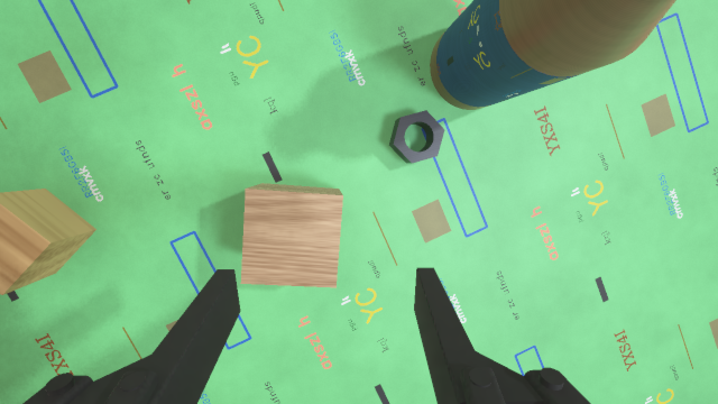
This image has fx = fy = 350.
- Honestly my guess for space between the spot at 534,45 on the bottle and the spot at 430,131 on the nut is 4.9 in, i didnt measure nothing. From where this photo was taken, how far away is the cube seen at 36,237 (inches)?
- about 7.9 in
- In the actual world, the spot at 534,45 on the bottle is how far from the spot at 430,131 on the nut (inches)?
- about 4.2 in
